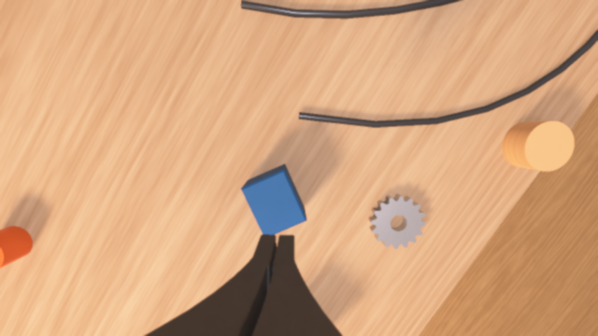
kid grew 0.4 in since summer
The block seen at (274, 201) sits 7.3 in from the camera.
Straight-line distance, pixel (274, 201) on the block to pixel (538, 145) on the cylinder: 7.3 in.
